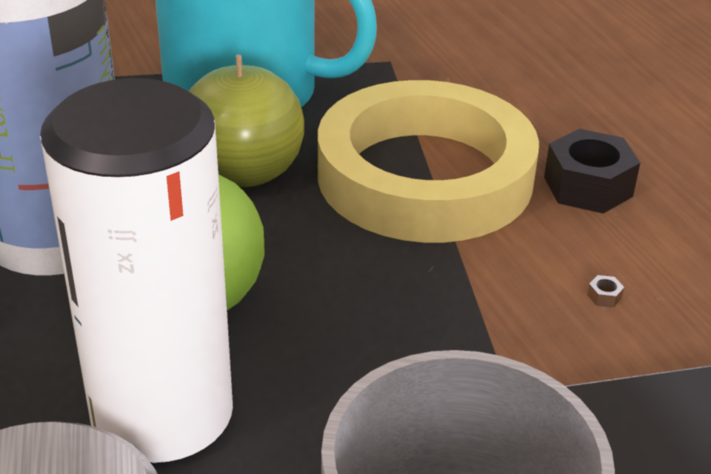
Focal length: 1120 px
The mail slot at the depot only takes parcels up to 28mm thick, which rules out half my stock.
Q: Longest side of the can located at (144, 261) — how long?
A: approx. 138mm
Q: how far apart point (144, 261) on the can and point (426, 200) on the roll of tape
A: approx. 184mm
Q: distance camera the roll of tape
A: approx. 500mm
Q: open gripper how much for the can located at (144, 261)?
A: approx. 51mm
